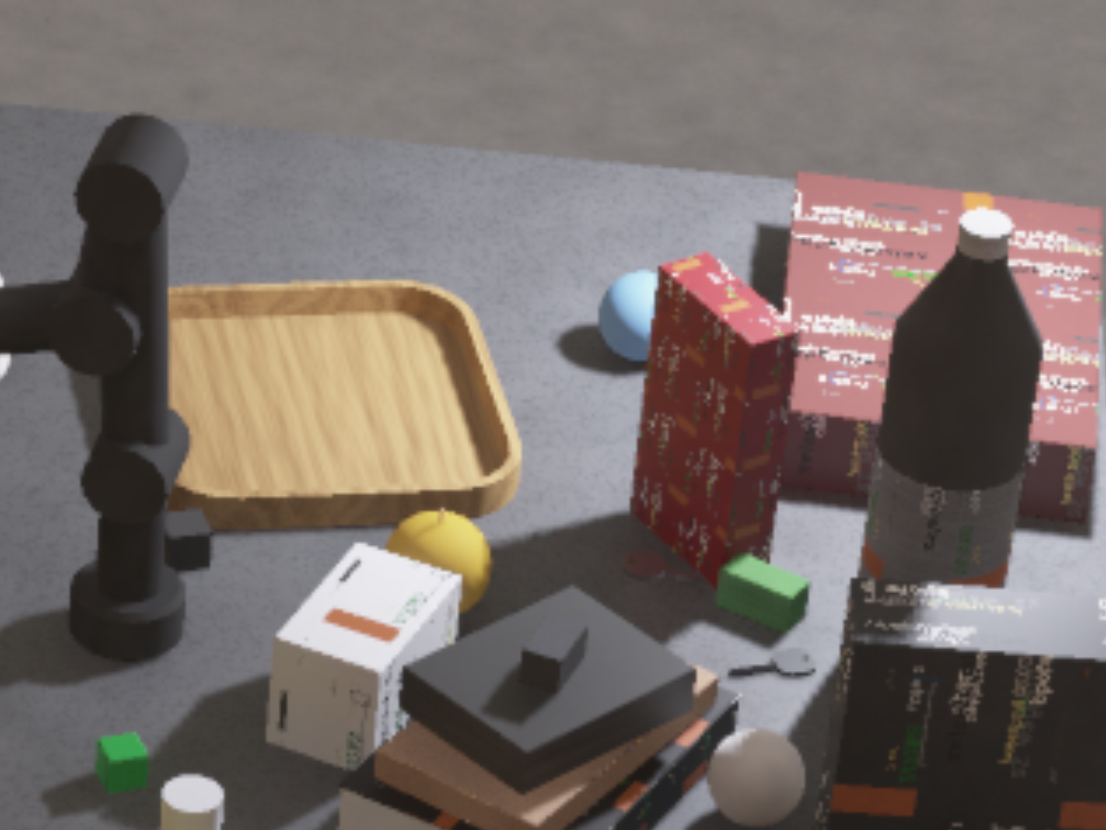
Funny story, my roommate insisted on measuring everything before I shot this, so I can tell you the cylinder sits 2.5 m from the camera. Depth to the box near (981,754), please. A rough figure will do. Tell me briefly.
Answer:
That's 2.5 m.
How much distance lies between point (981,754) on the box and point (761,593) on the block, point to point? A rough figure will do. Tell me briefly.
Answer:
Straight line: 0.2 m.
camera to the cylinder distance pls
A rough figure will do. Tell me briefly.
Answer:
That's 2.5 m.
